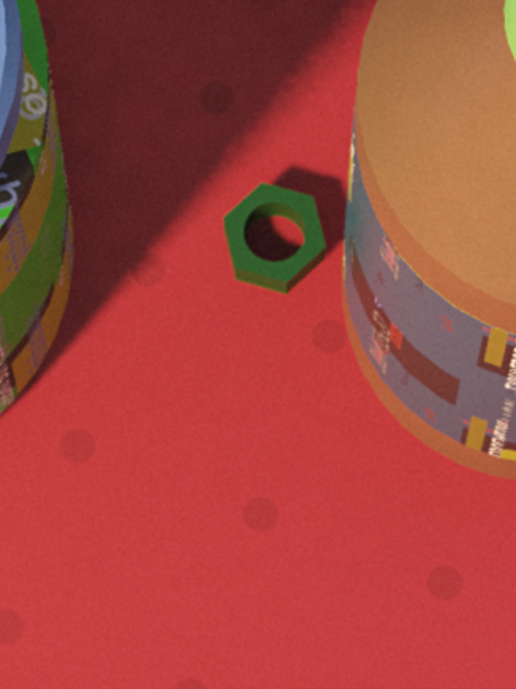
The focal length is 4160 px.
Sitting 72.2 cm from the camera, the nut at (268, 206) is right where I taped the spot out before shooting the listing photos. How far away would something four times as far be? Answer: It works out to 288.8 cm.
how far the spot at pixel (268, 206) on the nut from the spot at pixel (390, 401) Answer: Straight line: 4.1 cm.
